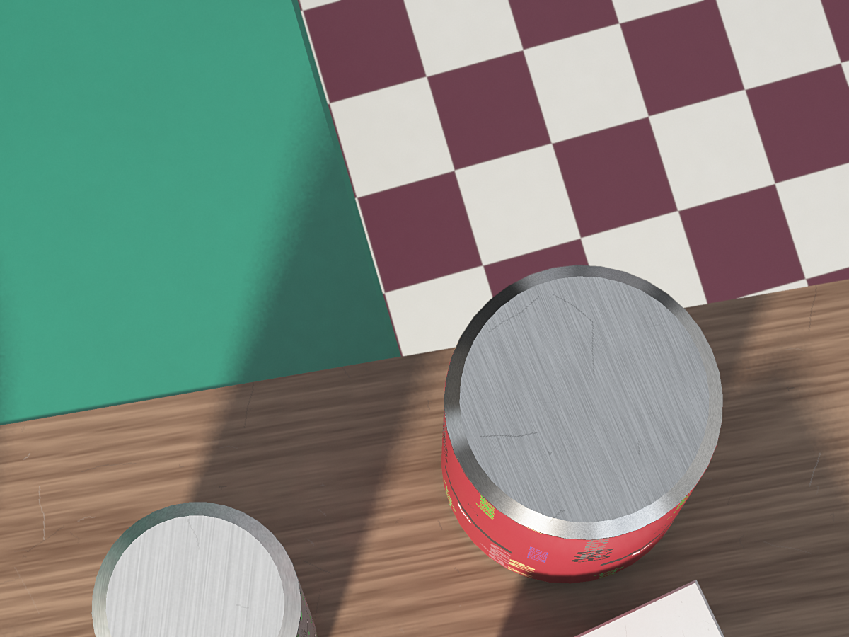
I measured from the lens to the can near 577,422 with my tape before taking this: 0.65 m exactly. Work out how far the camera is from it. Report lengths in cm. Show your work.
Distance from the camera = 65.0 cm, as given
Answer: 65.0 cm
